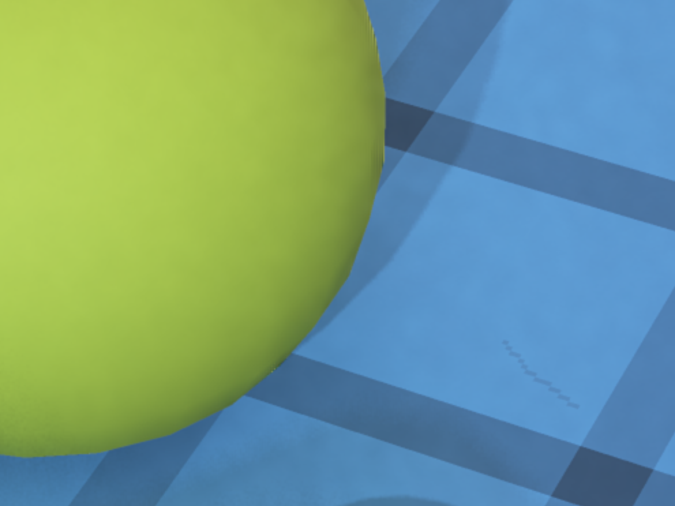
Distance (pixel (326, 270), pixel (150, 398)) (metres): 0.025
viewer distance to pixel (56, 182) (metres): 0.357
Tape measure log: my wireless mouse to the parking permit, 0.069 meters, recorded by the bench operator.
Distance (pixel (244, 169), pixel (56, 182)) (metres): 0.022
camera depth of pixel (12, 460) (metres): 0.407
